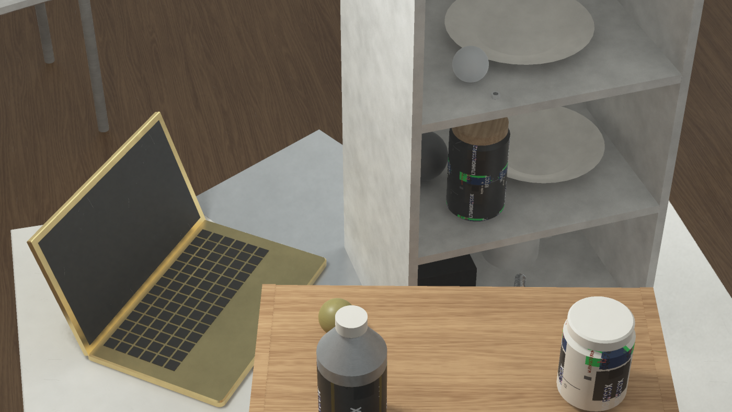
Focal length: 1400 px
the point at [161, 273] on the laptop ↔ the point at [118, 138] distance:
1.74 metres
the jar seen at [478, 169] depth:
1.7 metres
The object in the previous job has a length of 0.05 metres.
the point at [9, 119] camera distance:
3.73 metres
